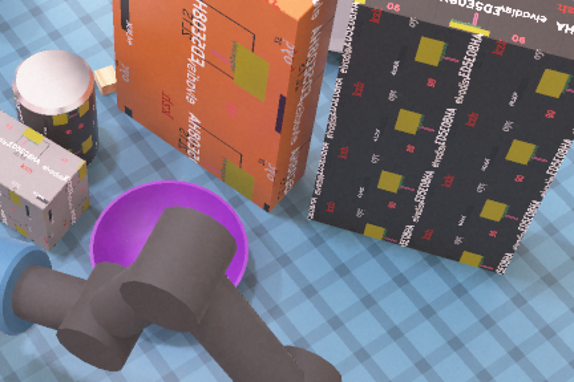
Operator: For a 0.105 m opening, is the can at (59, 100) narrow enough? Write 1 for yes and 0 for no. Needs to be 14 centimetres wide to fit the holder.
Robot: 1
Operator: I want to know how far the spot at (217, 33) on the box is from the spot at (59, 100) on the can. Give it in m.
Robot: 0.17 m
